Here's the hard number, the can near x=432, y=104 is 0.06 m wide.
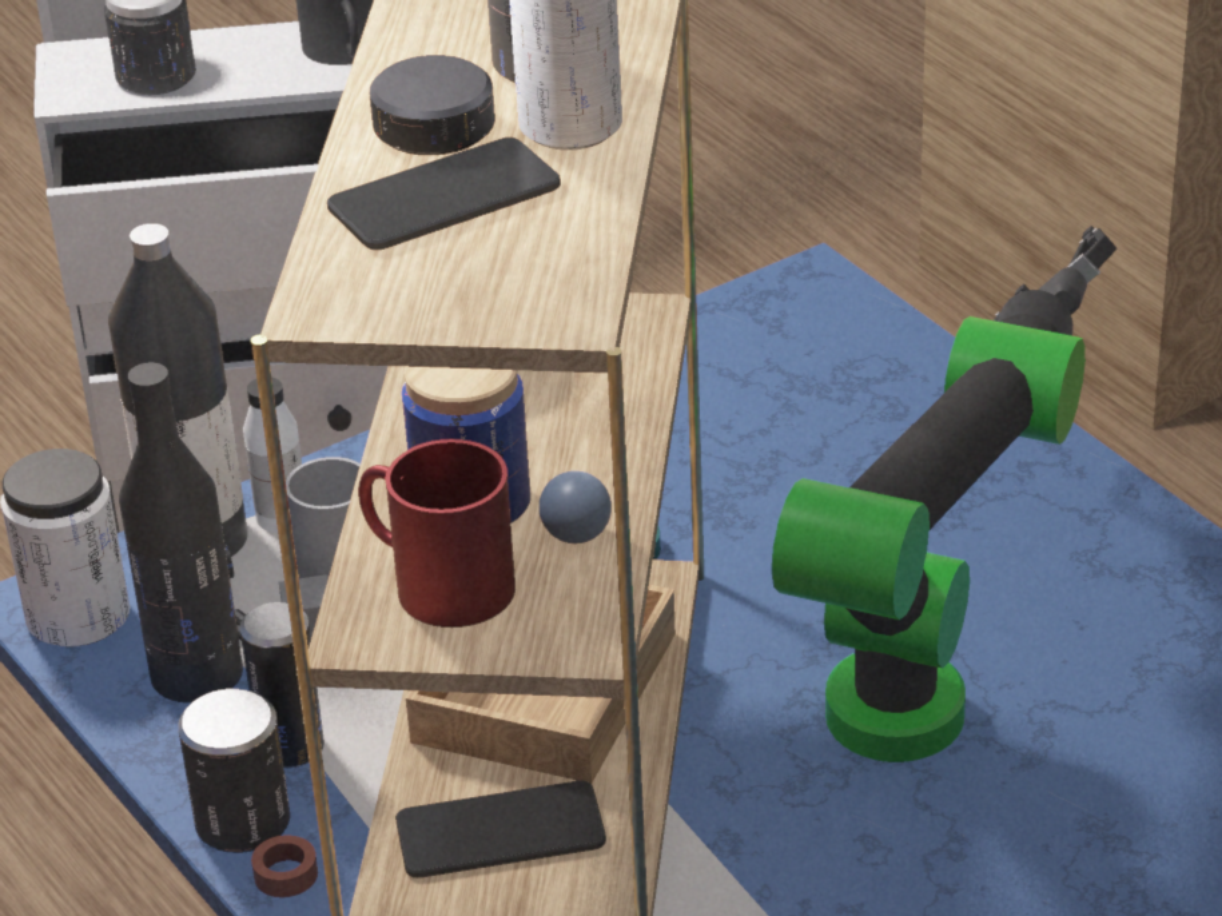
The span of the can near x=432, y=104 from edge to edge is 0.06 m.
